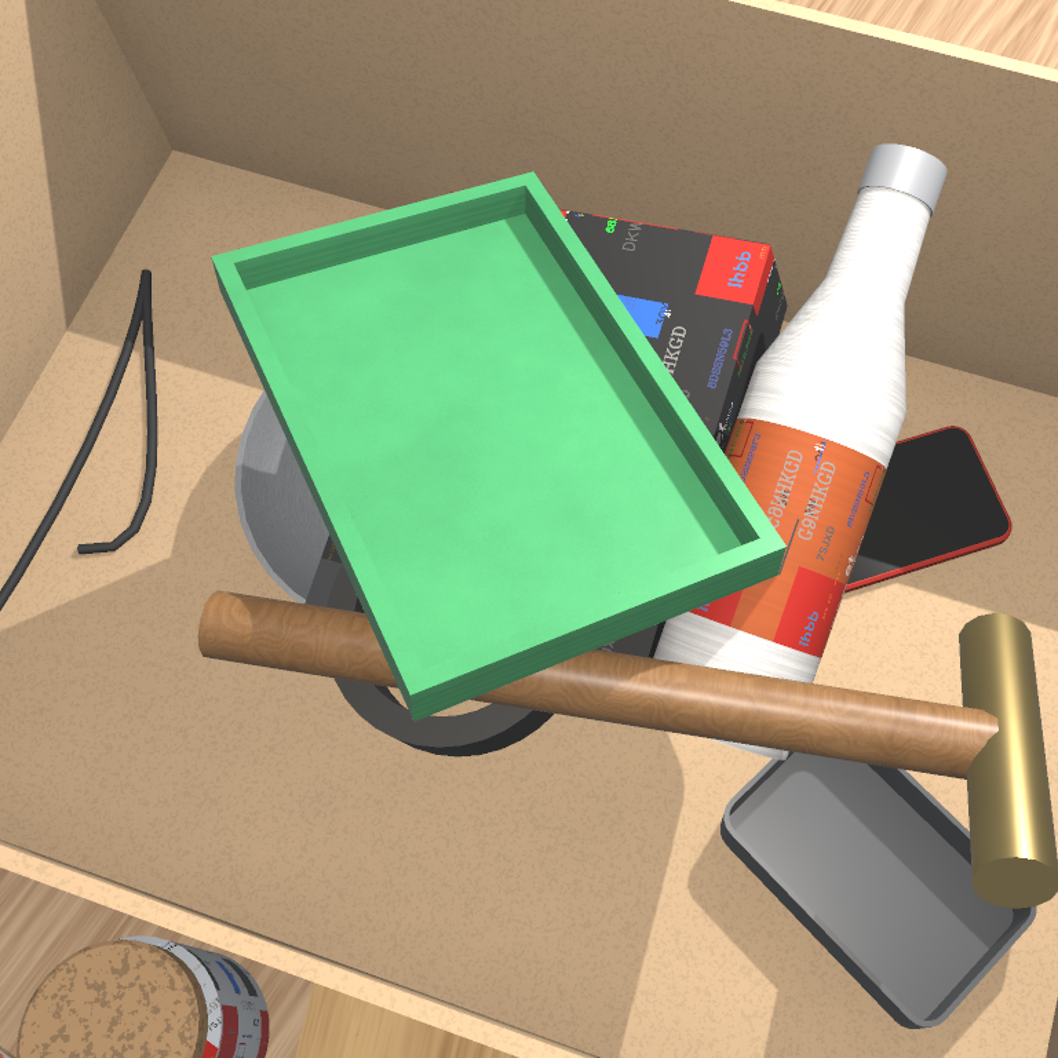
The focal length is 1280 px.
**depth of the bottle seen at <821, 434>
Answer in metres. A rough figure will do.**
0.46 meters.

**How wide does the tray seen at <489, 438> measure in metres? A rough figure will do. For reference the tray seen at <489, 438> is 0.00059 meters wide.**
About 0.14 meters, going by the photo. Is 0.00059 meters a typo?

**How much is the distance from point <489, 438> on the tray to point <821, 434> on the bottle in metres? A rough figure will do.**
0.12 meters.

